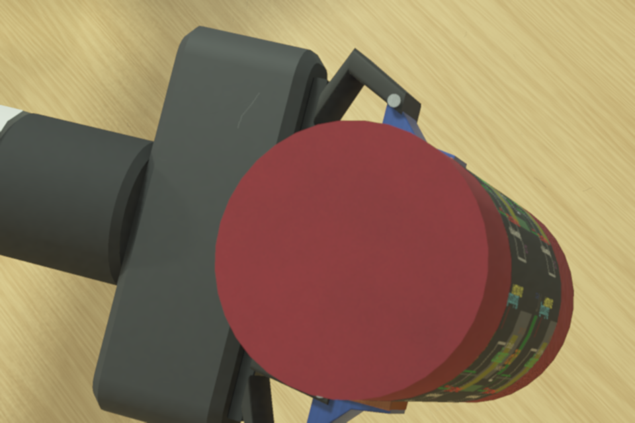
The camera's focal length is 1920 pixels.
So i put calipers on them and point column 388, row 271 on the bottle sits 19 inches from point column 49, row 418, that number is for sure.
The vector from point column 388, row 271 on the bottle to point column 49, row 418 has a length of 19 inches.
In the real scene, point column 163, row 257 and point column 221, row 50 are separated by 3.1 inches, point to point.
